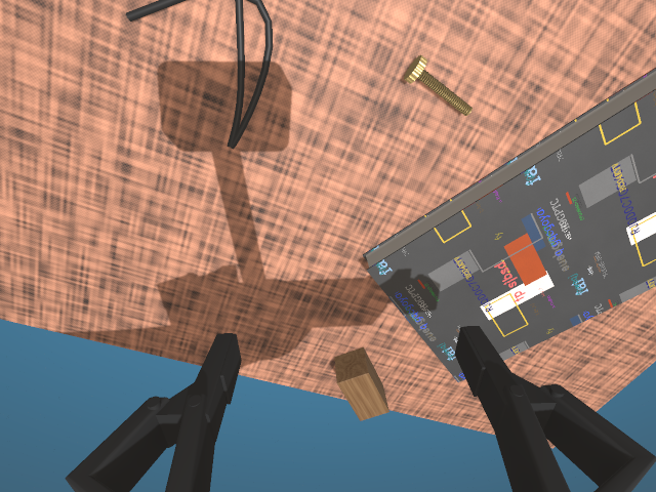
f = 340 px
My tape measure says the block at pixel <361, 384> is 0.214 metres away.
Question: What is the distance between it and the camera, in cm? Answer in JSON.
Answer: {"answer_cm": 21.4}

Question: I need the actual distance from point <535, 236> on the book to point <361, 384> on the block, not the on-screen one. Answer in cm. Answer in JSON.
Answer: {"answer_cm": 13.2}

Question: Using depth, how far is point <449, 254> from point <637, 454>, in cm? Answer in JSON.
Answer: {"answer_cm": 10.8}

